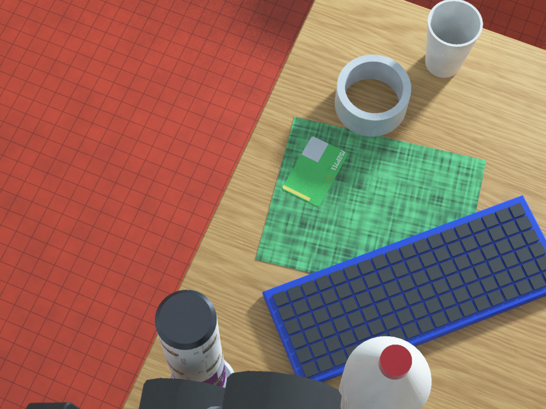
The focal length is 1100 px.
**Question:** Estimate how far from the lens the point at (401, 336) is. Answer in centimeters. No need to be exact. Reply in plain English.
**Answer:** Somewhere near 134 centimetres.

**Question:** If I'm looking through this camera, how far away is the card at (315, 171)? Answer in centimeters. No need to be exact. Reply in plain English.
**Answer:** Estimated at 143 centimetres.

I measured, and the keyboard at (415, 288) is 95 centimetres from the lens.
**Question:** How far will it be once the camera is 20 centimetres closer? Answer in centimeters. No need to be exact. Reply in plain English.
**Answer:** That would be 75 centimetres.

